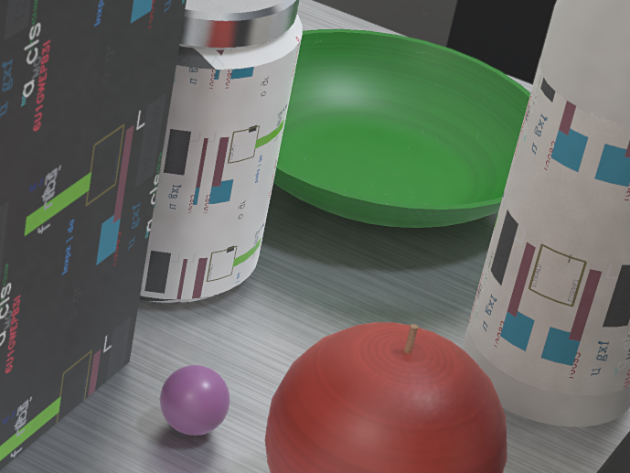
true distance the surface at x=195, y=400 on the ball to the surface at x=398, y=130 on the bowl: 10.3 inches
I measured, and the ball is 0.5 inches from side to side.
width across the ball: 0.5 inches
